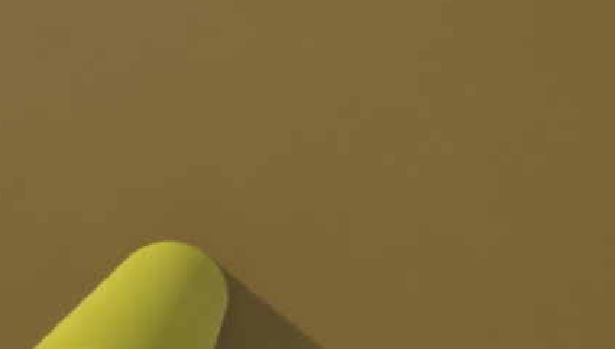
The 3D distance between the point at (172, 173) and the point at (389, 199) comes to 0.063 m.
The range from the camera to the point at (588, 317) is 0.209 m.
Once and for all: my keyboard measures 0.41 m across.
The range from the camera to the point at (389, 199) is 0.204 m.
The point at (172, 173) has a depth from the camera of 0.202 m.
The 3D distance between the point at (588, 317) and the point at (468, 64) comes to 0.088 m.
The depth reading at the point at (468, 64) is 0.2 m.
